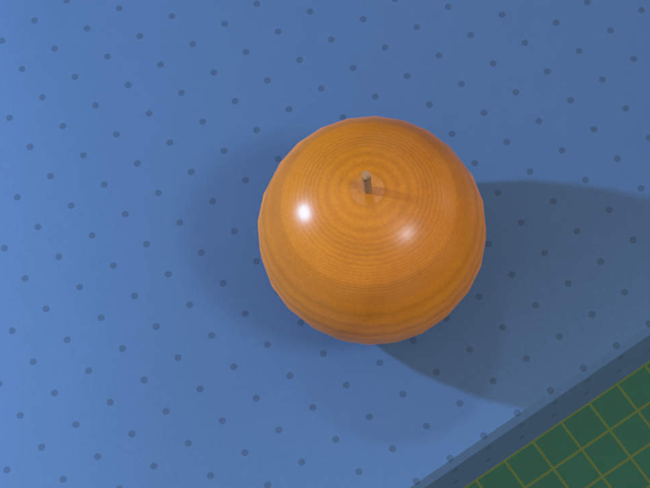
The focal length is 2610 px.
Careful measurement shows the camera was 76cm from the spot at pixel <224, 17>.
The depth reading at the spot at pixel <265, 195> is 69.8cm.
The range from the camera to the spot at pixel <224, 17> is 76cm.
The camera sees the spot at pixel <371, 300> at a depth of 67.8cm.
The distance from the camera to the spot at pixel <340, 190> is 67.7cm.
